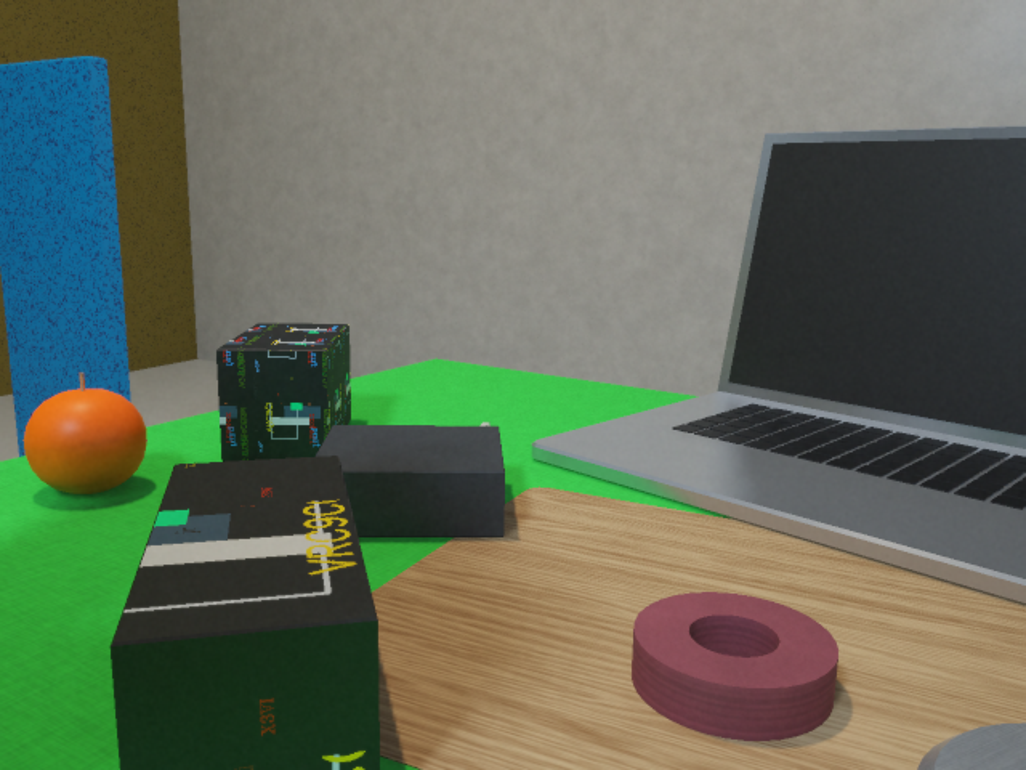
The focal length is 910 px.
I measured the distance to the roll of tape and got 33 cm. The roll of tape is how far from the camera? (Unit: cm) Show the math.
Distance from the camera: about 33.0 cm (from the question)
So the depth is 33.0 cm.
